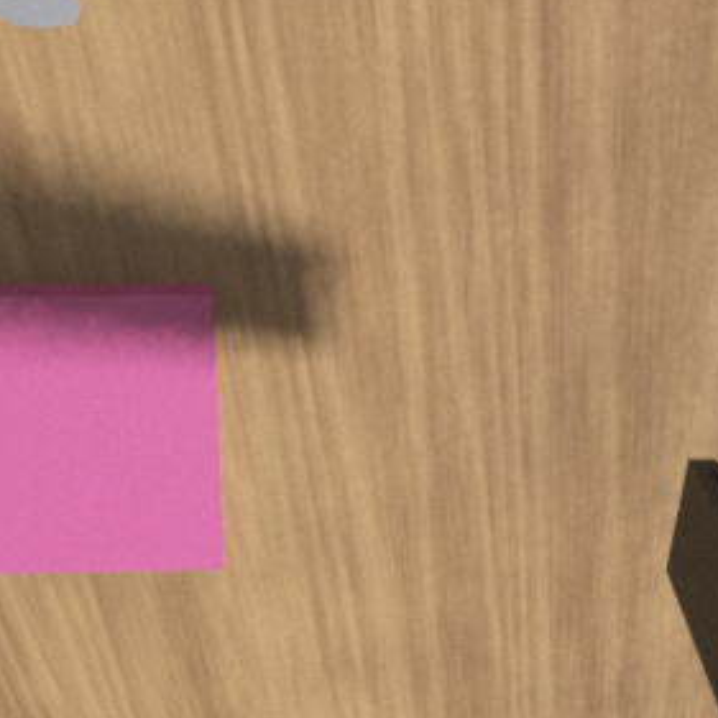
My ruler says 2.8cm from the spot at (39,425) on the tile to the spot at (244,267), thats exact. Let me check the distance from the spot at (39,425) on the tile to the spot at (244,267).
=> It comes to 2.8cm.
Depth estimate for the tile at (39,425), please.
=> The depth is 11.8cm.
